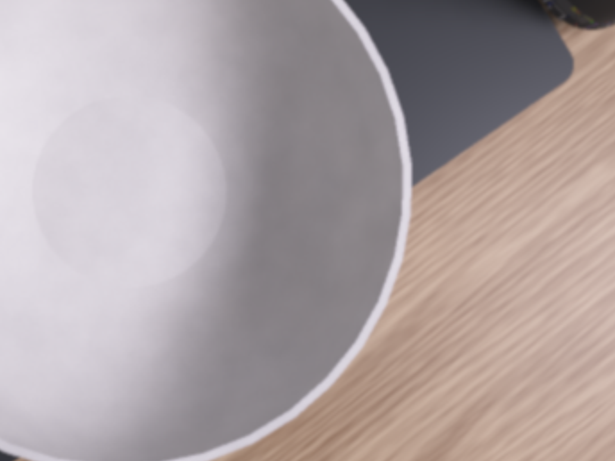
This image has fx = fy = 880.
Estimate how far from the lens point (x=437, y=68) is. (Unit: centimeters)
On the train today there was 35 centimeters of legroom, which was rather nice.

39.3 centimeters

